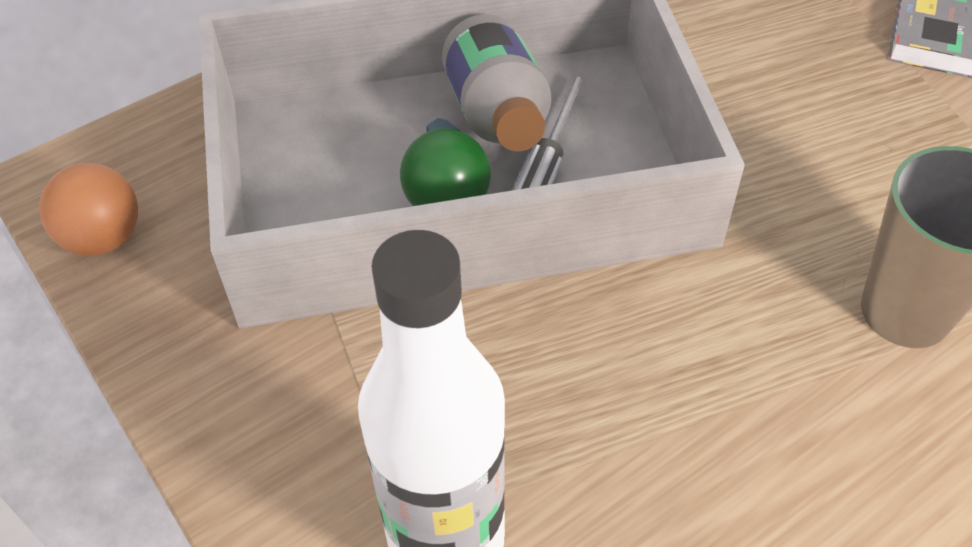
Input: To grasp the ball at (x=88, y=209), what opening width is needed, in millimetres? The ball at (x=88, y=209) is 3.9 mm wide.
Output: Roughly 55 mm. The 3.9 mm figure must have the wrong number or unit.
